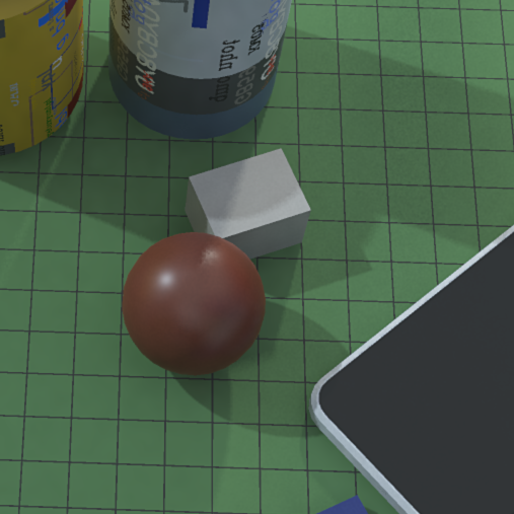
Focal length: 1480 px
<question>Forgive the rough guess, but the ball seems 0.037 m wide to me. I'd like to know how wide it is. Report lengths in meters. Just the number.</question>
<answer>0.042</answer>
